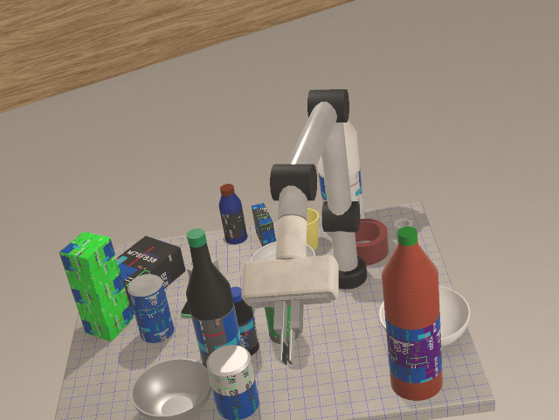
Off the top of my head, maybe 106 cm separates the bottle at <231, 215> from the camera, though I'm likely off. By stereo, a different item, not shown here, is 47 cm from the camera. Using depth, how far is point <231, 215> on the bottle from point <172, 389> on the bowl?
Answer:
I get 46 cm.
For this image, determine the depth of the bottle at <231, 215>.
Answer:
186 cm from the camera.
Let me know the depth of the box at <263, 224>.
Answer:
I'd say 182 cm.
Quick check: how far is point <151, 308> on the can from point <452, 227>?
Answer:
About 197 cm apart.
